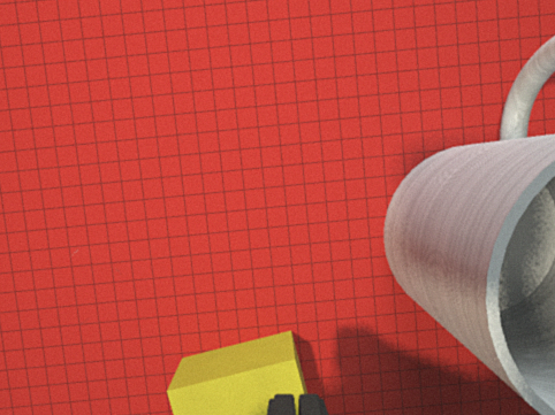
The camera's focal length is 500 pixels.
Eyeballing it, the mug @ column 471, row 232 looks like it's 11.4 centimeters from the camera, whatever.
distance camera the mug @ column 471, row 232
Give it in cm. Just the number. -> 13.6
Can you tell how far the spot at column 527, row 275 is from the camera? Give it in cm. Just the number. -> 22.9
